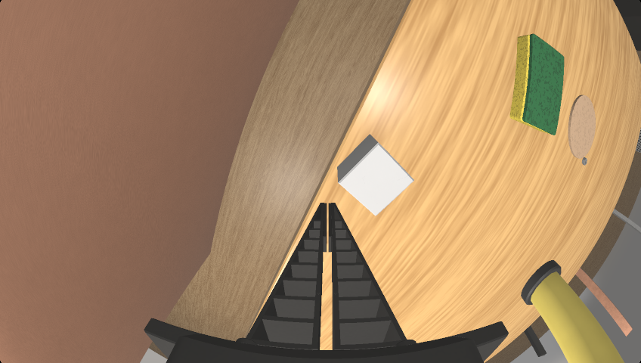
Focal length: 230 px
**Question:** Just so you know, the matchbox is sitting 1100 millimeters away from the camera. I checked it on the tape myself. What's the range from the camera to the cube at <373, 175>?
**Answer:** 154 millimeters.

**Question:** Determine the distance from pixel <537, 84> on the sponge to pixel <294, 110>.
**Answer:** 953 millimeters.

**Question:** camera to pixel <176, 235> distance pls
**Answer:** 719 millimeters.

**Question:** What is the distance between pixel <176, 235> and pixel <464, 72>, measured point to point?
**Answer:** 919 millimeters.

